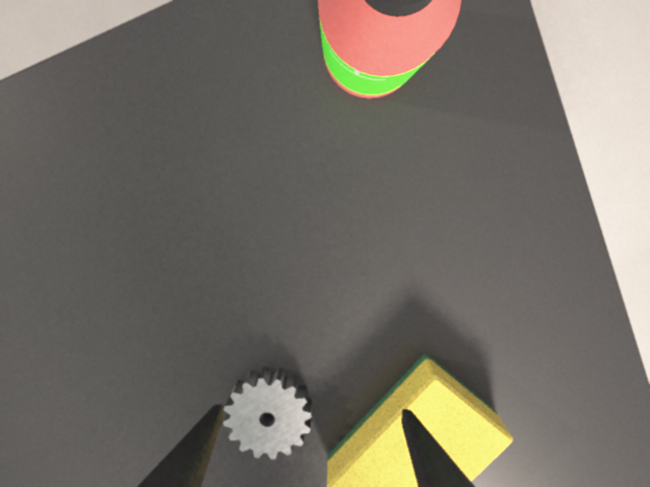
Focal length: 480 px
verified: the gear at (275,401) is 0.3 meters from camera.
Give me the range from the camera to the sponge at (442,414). 0.283 meters
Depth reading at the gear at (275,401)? 0.3 meters
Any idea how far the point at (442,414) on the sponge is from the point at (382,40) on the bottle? 0.212 meters
